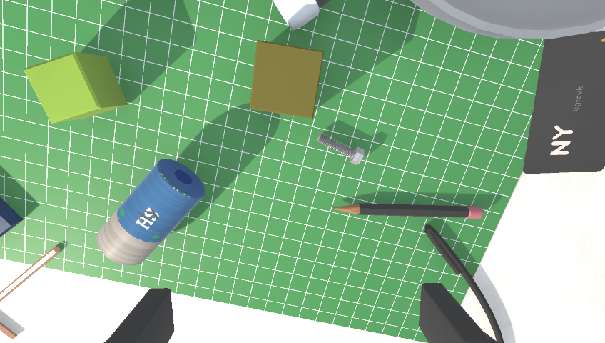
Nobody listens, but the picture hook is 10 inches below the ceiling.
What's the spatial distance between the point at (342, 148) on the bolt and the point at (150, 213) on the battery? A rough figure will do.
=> Roughly 5 inches in a straight line.
